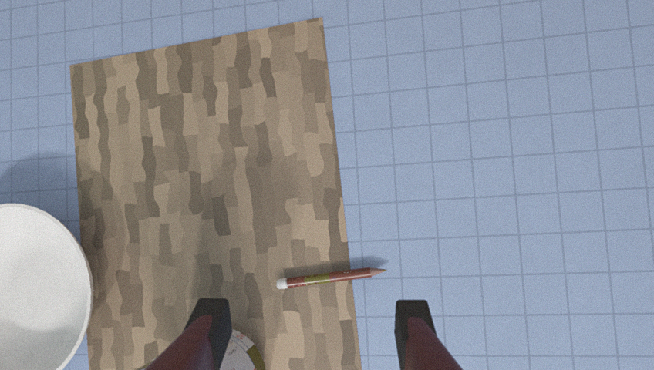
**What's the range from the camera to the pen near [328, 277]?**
about 33 cm

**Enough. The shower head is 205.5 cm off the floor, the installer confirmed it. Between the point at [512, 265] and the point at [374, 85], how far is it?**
about 16.9 cm

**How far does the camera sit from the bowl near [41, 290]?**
about 37.8 cm

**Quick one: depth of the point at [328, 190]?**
about 34.2 cm

